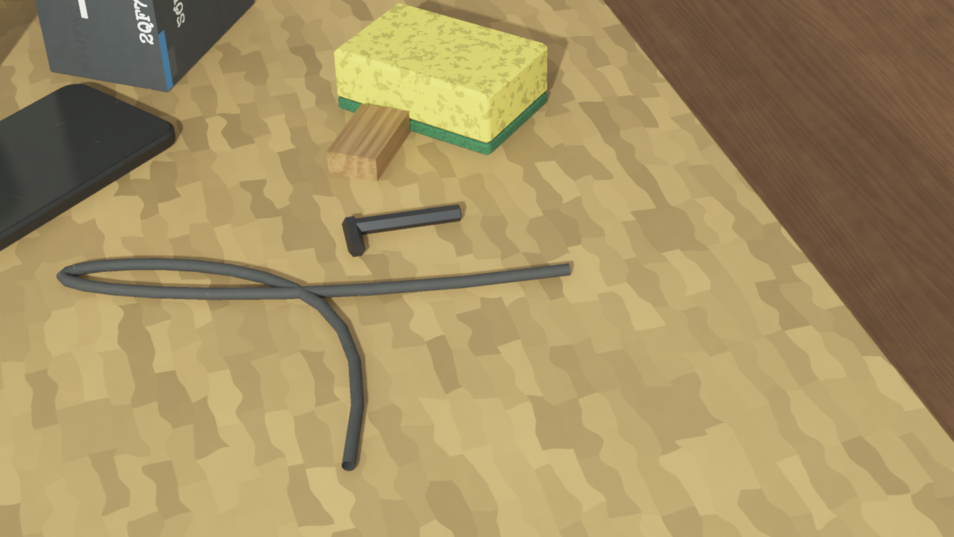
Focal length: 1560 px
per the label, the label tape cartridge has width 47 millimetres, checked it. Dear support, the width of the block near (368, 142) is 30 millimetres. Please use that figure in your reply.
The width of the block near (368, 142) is 30 millimetres.
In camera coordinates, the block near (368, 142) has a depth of 780 millimetres.
